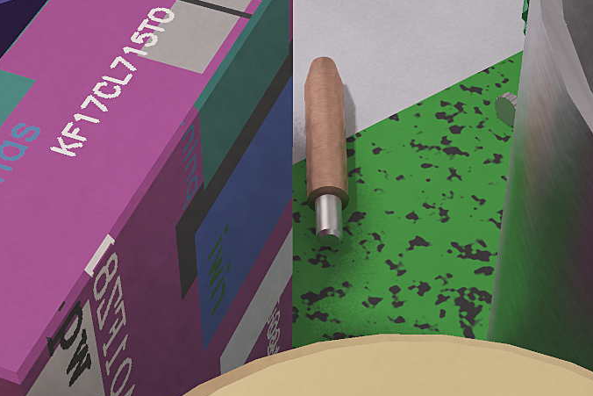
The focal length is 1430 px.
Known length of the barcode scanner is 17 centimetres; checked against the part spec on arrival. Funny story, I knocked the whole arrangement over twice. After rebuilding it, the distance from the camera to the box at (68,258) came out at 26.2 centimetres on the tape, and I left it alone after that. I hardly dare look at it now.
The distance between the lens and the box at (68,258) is 26.2 centimetres.
